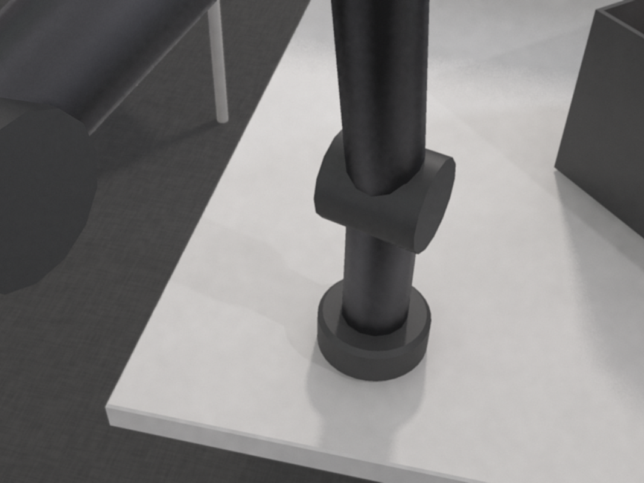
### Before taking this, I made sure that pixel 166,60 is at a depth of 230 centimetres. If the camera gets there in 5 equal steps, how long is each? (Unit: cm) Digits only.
46

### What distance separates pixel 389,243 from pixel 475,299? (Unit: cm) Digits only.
17.2

